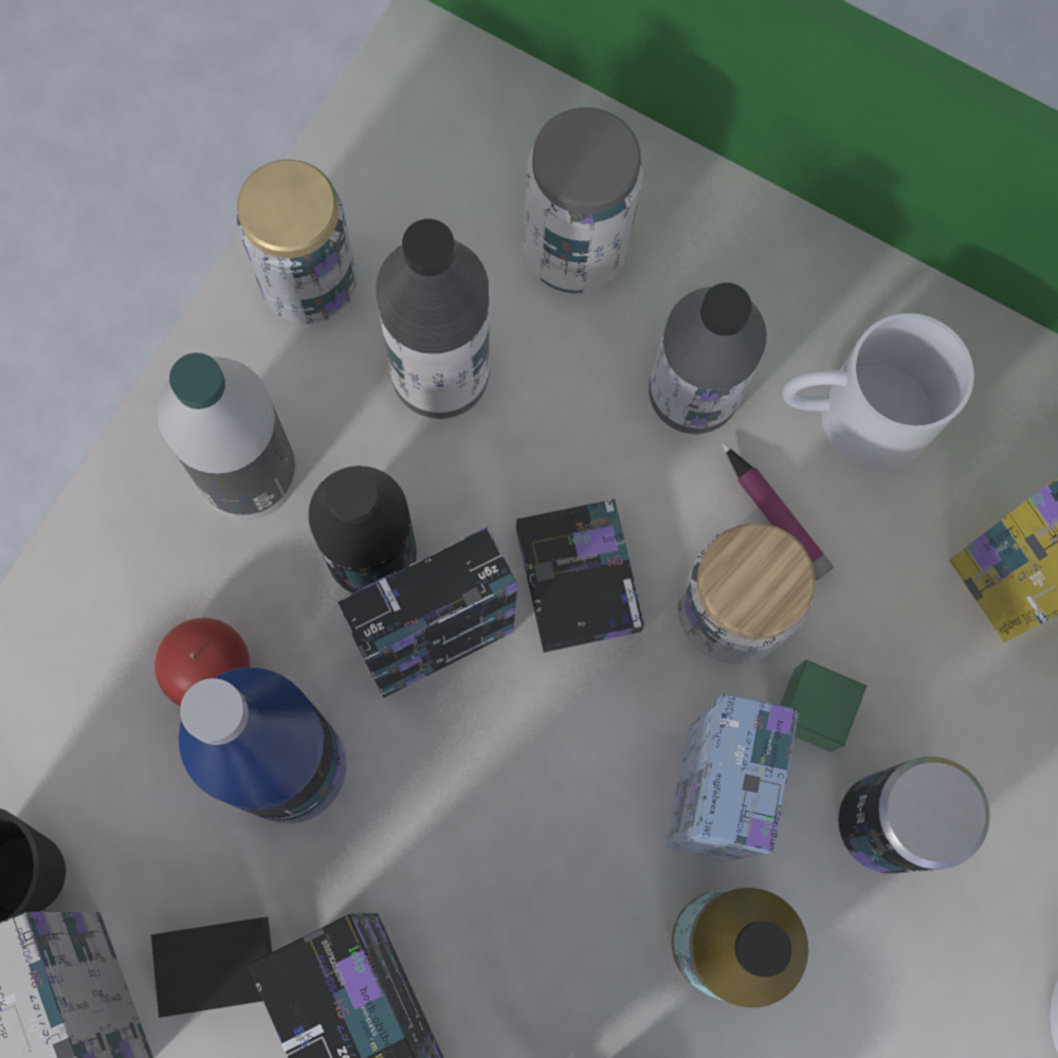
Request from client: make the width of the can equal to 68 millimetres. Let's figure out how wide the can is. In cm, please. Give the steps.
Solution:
Distance ≈ 93.0 cm
Edges: (908, 761), (918, 871)
Span in the image = √((918 − 908)² + (871 − 761)²) = 110 px
Focal length ≈ 1570 px
Actual span = distance × span in the image / focal length = 93.0 × 110 / 1570 = 6.5 cm
